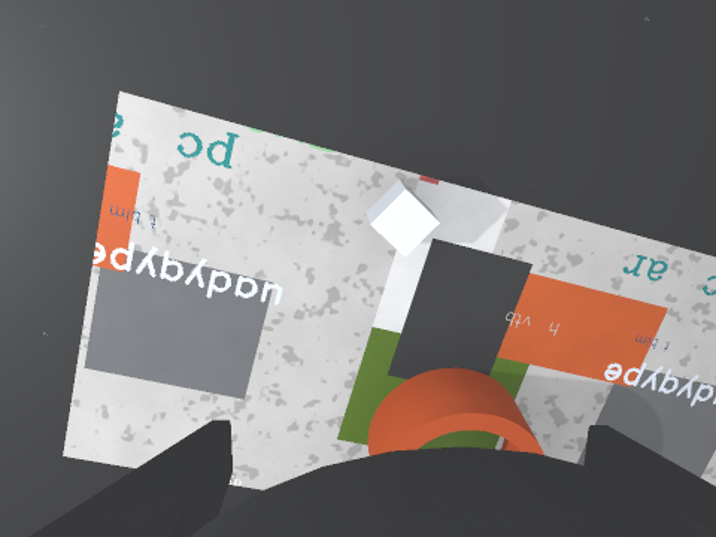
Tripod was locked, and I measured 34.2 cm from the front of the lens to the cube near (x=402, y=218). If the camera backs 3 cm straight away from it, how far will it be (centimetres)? 37.2 cm
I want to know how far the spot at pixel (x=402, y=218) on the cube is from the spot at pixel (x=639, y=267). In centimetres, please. Roughly 16.9 cm
